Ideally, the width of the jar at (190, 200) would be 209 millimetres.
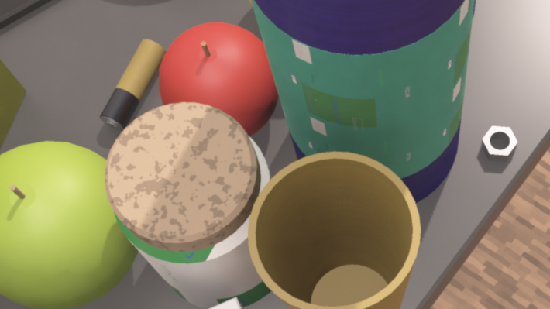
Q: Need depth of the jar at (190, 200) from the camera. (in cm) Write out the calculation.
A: Physical span ≈ 5.7 cm
Edge pixels: (111, 205), (252, 205)
Span in pixels = 252 - 111 = 141 px
Focal length ≈ 910 px
Depth = focal length × physical span / span in pixels = 910 × 5.7 / 141 = 36.8 cm
